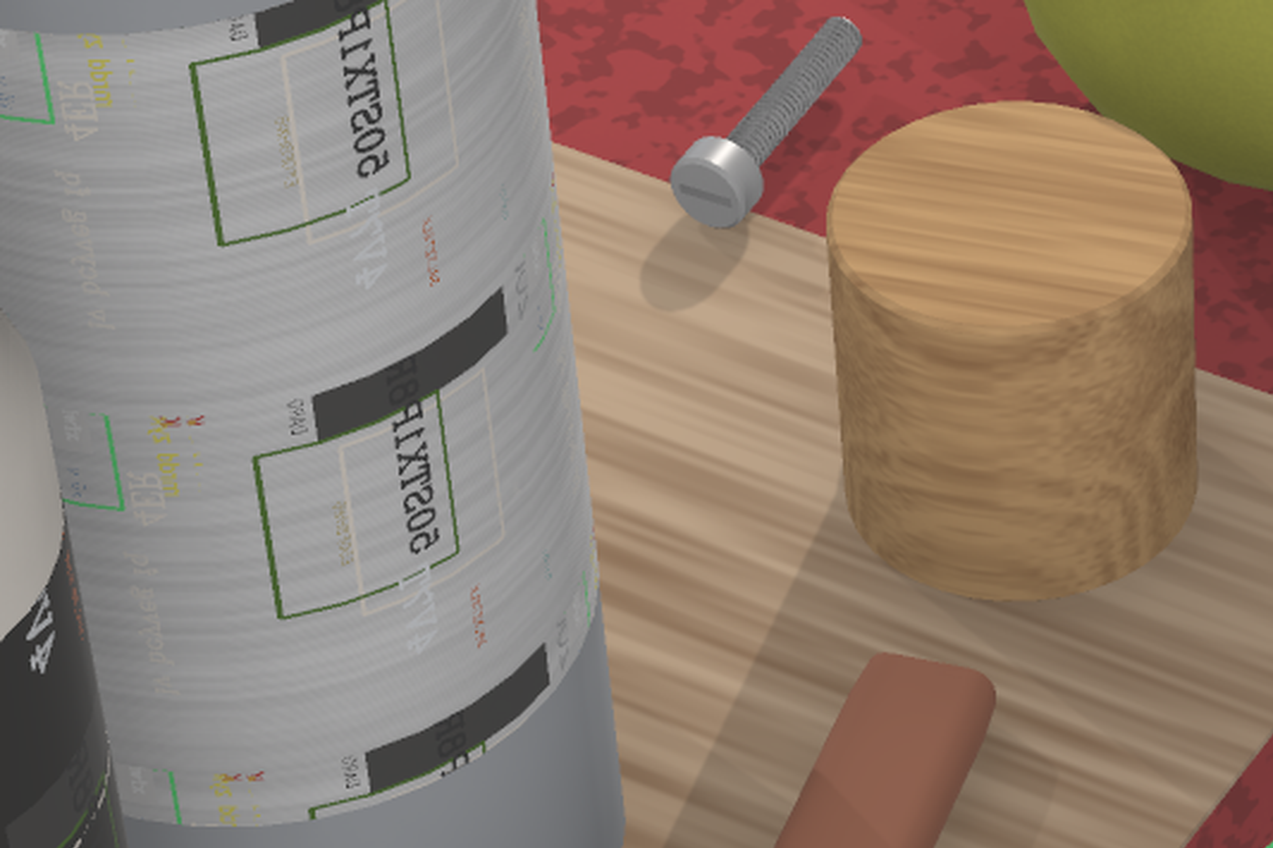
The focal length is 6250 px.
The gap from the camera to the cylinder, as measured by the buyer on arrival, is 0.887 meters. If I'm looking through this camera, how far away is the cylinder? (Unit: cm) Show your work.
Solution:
Depth ≈ 88.7 cm (given)
No estimate is needed, so the answer is 88.7 cm.
